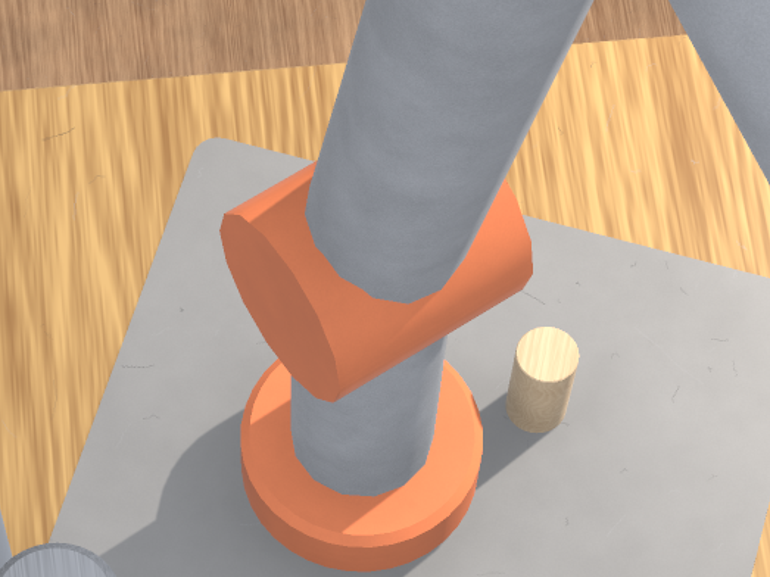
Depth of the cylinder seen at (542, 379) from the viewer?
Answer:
~1041 mm
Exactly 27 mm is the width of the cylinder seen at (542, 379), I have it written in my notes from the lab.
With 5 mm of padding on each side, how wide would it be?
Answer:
37 mm
